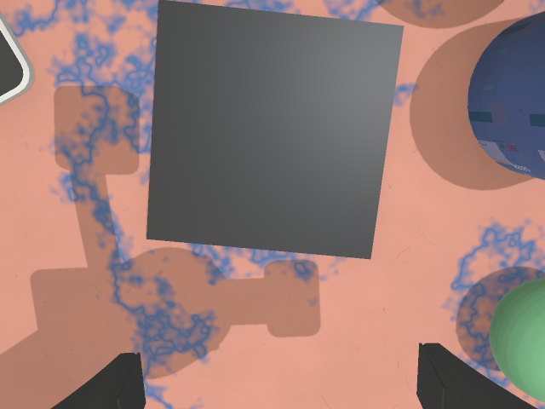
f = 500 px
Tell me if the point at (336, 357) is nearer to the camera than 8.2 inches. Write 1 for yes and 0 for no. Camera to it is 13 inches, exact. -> 0
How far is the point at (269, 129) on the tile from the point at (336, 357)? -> 6.1 inches
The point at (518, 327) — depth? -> 10.8 inches
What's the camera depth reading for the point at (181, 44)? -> 11.2 inches
